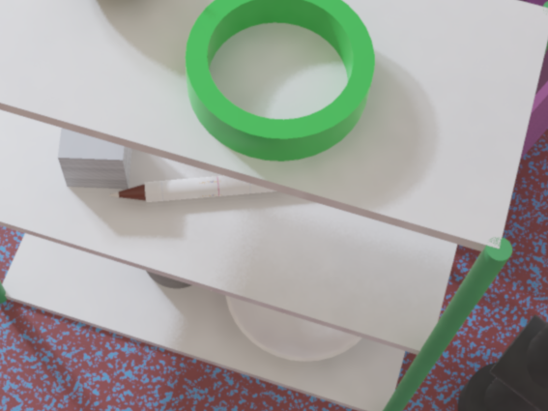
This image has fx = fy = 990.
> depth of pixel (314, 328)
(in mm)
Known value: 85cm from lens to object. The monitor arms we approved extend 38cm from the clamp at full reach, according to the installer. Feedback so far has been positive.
The camera is 850 mm from pixel (314, 328).
